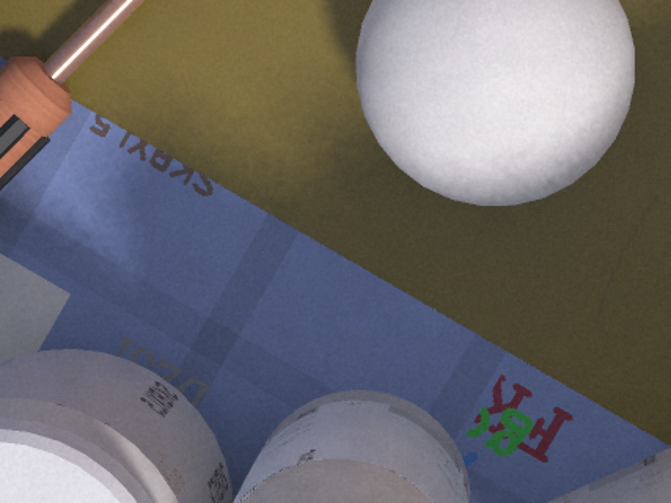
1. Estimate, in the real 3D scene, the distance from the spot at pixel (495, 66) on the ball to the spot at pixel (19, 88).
106 mm
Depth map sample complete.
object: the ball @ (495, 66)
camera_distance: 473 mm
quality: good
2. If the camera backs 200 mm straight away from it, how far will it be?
673 mm
